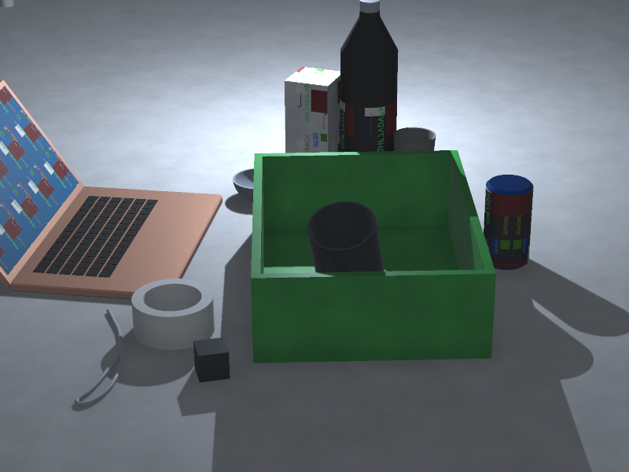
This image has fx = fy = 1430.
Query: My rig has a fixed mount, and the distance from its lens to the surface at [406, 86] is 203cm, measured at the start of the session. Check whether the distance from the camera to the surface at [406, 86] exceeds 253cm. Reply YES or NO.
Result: NO
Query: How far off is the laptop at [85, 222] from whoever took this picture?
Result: 160cm
